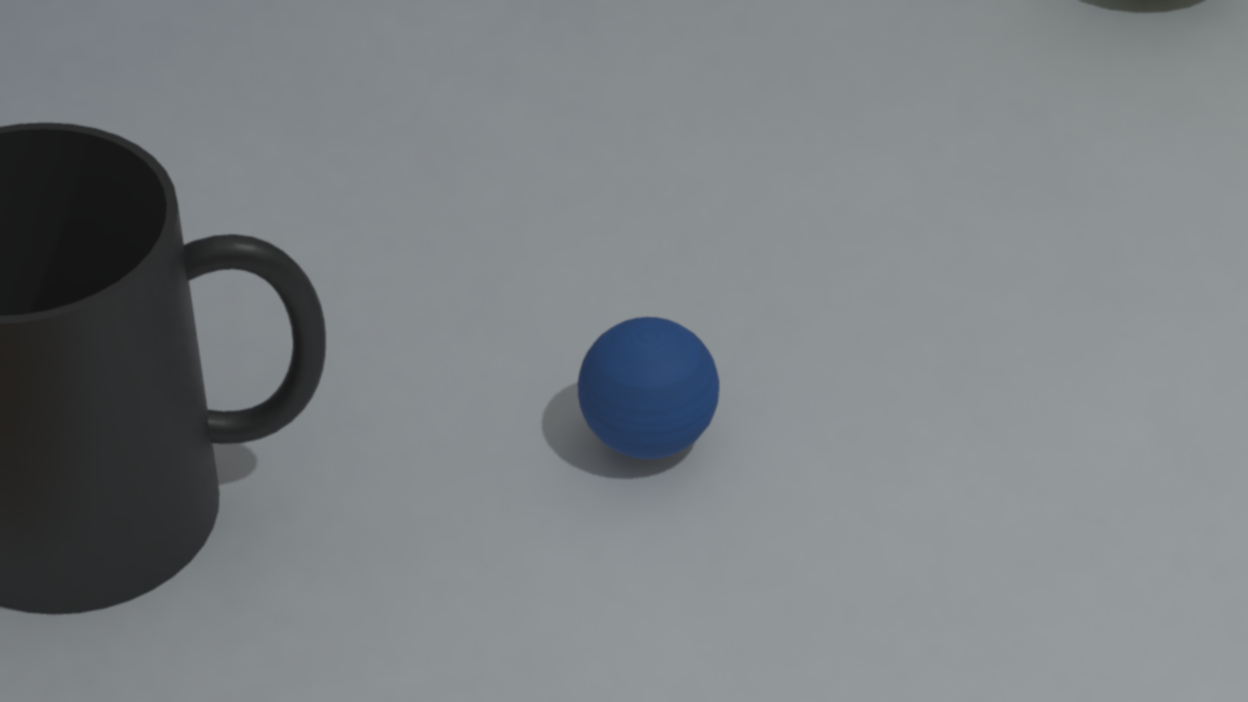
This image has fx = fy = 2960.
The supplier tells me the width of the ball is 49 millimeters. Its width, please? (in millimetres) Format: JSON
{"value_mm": 49}
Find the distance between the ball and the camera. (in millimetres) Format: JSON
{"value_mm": 1013}
